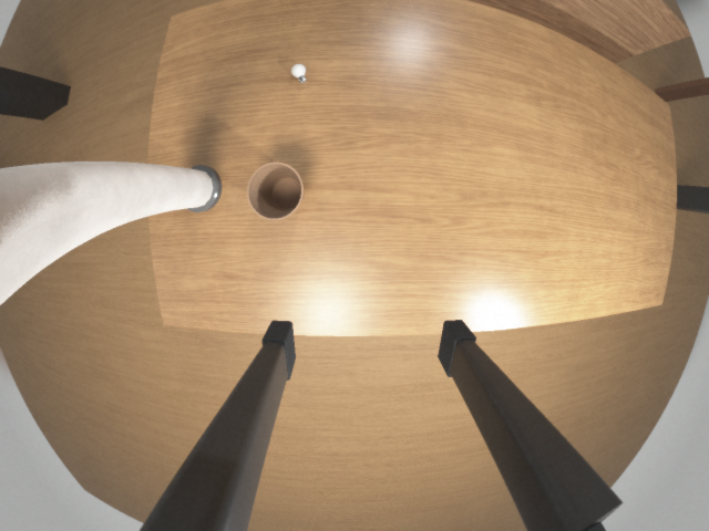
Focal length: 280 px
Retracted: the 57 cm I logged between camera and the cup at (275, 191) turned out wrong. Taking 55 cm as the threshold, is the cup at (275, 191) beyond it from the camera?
No.

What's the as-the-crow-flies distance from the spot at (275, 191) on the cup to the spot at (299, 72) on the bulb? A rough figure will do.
The 3D distance between the spot at (275, 191) on the cup and the spot at (299, 72) on the bulb comes to 22 cm.

